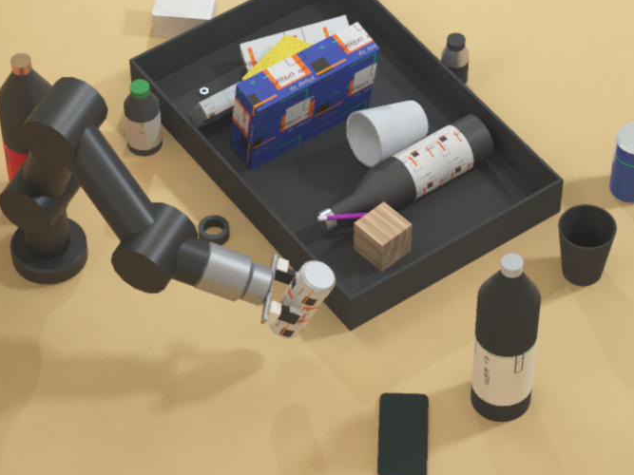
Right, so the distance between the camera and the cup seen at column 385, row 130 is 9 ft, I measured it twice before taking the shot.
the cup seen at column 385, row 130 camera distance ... 9 ft.
